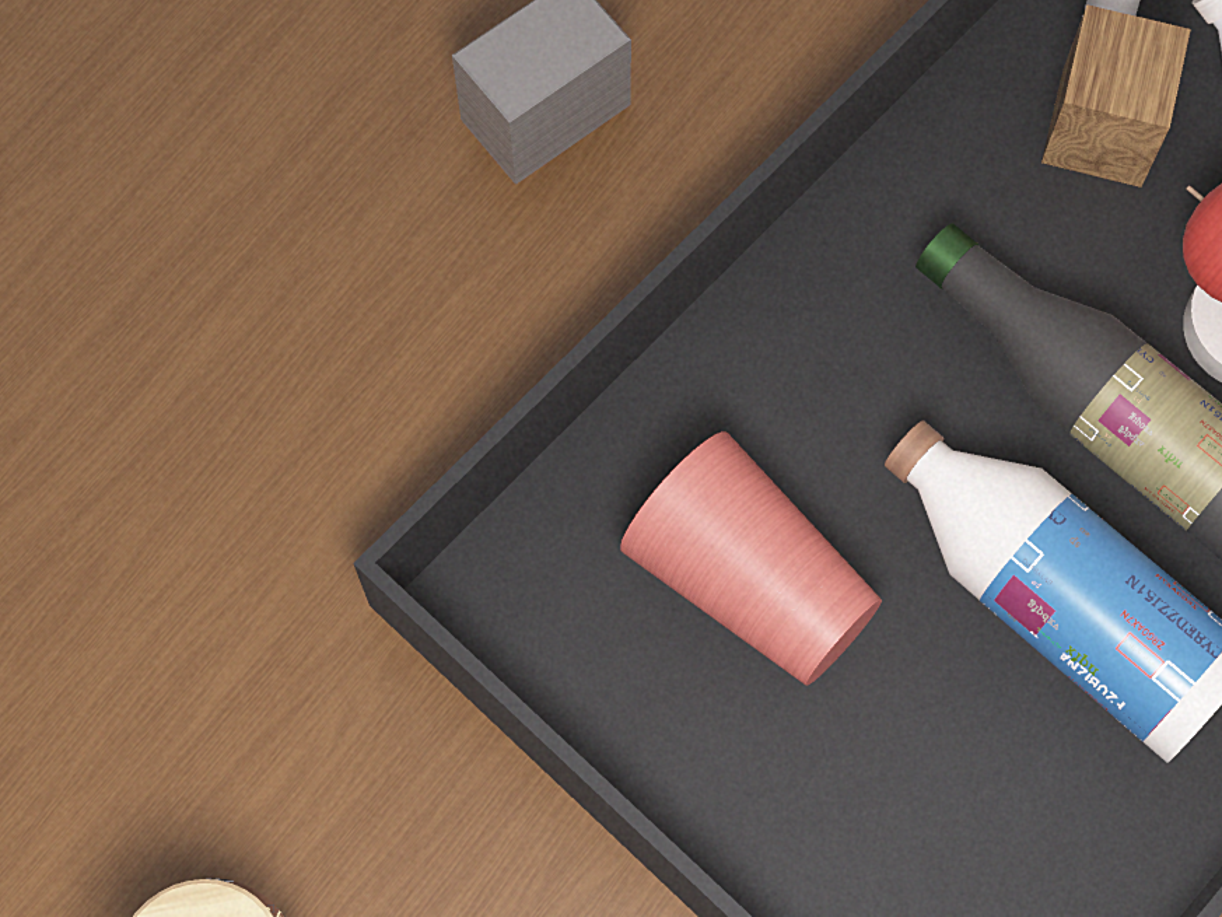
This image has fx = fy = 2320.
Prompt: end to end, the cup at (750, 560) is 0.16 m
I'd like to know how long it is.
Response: 0.16 m

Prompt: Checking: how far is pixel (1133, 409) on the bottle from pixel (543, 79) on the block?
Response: 0.469 m

